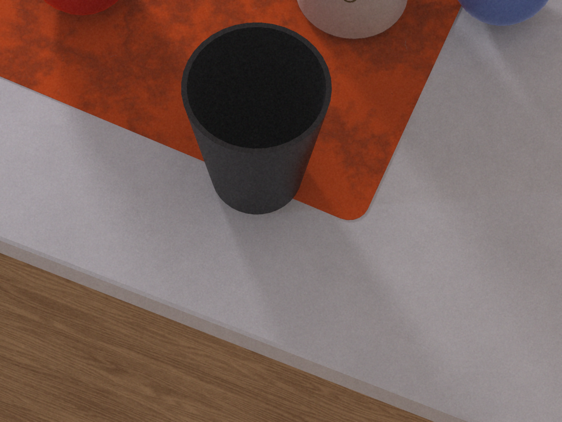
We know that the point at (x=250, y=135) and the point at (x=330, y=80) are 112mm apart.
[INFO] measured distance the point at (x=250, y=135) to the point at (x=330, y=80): 112mm
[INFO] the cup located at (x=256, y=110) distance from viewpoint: 686mm
